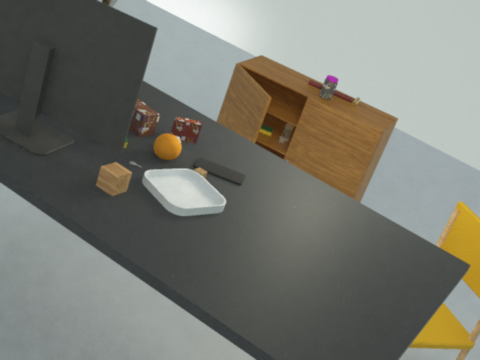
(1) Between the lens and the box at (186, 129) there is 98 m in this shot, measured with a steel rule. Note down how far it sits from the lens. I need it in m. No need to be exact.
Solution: 98 m can't be right. It looks like about 2.4 m.
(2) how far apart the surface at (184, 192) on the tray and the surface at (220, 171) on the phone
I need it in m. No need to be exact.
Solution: 0.2 m
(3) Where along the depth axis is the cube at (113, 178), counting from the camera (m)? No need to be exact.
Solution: 2 m
